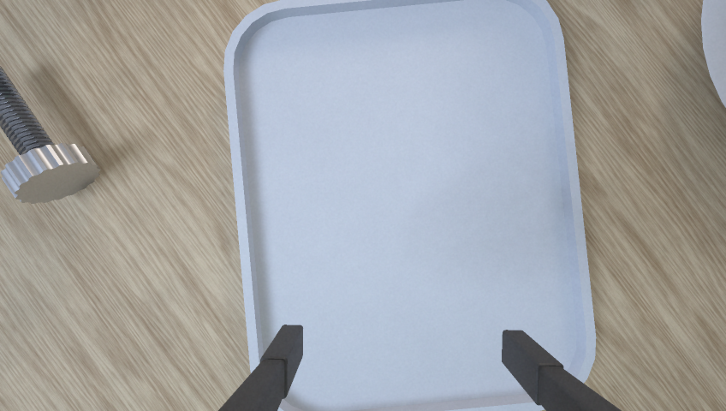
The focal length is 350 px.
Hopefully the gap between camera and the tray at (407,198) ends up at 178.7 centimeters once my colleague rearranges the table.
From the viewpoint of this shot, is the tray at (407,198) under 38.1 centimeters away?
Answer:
yes
